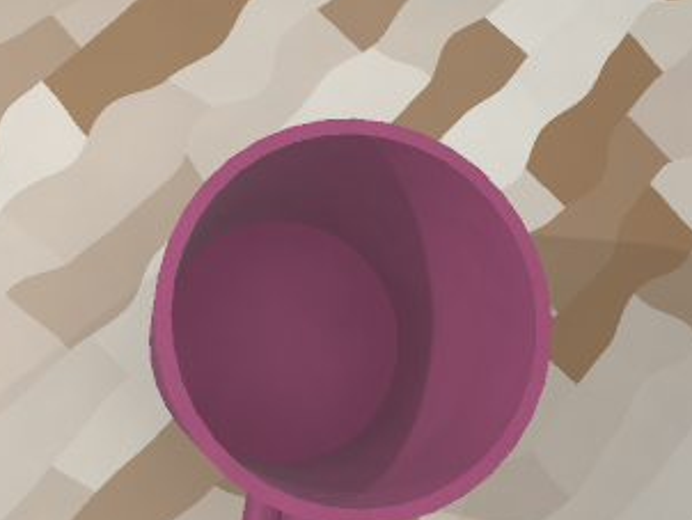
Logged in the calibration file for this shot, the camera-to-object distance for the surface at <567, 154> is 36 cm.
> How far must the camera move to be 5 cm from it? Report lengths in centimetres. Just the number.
31
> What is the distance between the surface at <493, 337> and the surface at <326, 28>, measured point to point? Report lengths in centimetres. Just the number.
16.3
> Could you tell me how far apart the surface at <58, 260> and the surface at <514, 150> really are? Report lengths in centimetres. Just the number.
18.7
